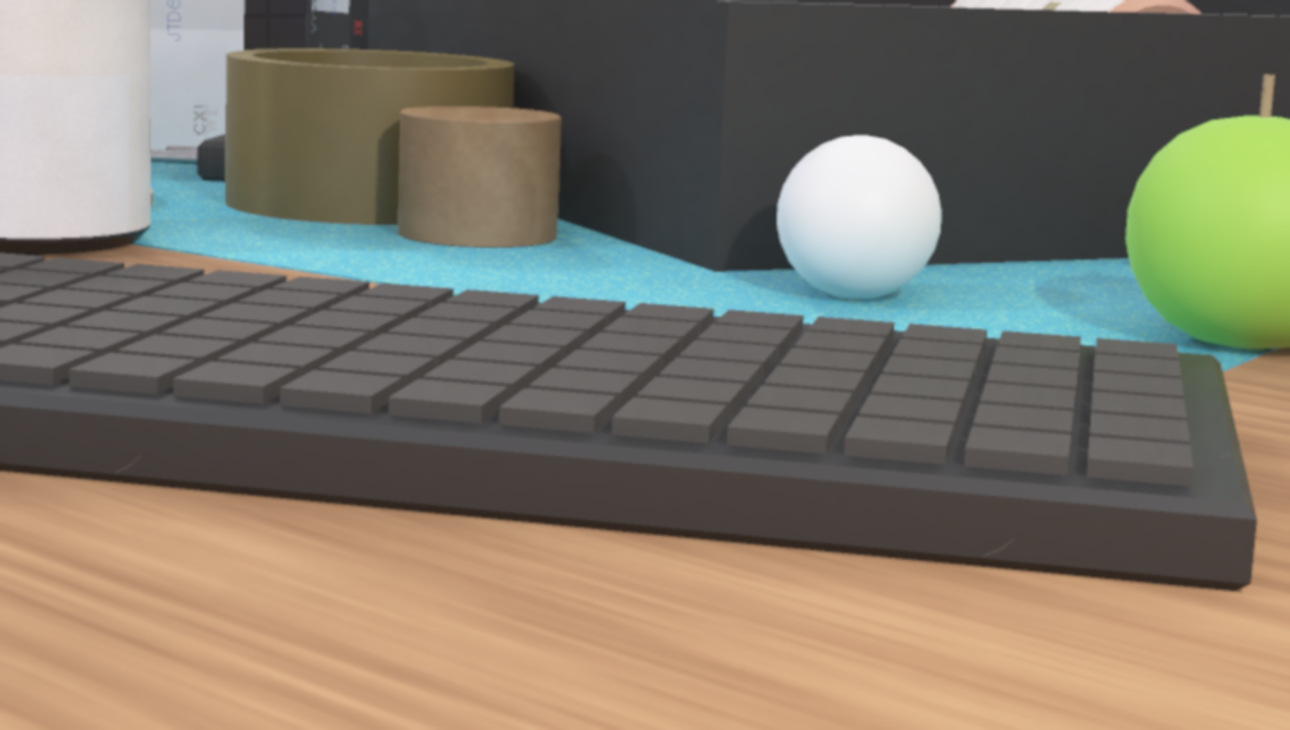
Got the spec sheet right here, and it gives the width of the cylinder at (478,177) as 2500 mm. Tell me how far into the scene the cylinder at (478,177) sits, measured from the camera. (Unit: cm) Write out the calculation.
2500 mm can't be right, so I'll go by the picture.
True span ~ 4.7 cm
Edges: (398, 174), (558, 179)
Apparent span = sqrt((558 - 398)**2 + (179 - 174)**2) = 160 px
Focal length ~ 2240 px
Distance = focal length * true span / apparent span = 2240 * 4.7 / 160 = 65.8 cm
